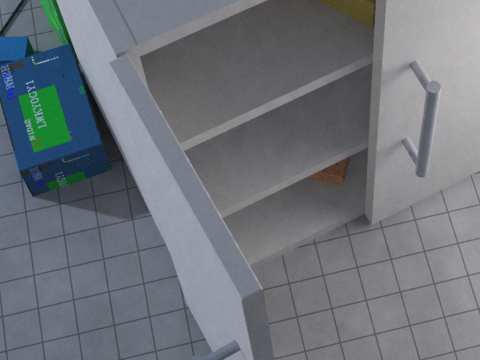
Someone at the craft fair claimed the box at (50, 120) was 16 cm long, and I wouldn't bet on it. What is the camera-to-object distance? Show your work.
True span: about 13.7 cm
Edges: (29, 56), (70, 184)
Span in the image = sqrt((70 - 29)^2 + (184 - 56)^2) = 134 px
Focal length: about 1210 px
Depth = focal length * true span / span in the image = 1210 * 13.7 / 134 = 123.7 cm
